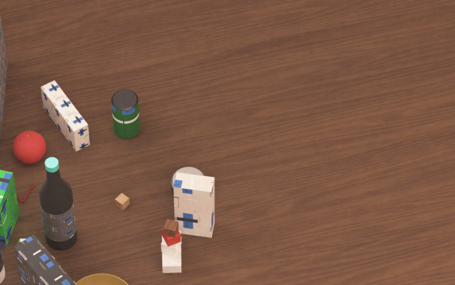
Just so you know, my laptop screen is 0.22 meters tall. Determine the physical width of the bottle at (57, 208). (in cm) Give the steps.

Depth ≈ 384.3 cm
Edges: (40, 205), (73, 201)
Span in the image = sqrt((73 - 40)^2 + (205 - 201)^2) = 33 px
Focal length ≈ 1670 px
Actual span = depth * span in the image / focal length = 384.3 * 33 / 1670 = 7.6 cm
